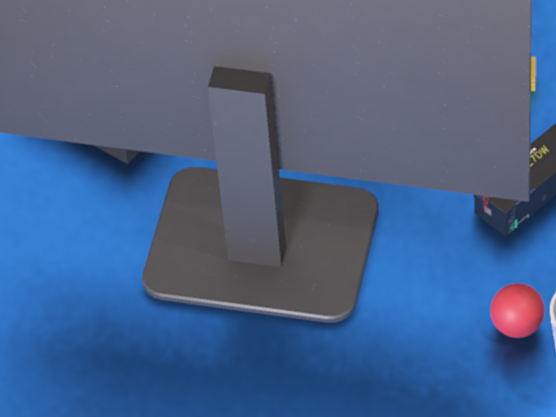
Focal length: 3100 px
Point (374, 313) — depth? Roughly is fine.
311 cm
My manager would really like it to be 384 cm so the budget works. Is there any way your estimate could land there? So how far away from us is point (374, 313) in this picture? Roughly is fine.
311 cm
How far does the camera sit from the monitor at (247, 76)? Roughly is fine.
294 cm
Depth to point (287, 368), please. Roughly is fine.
307 cm
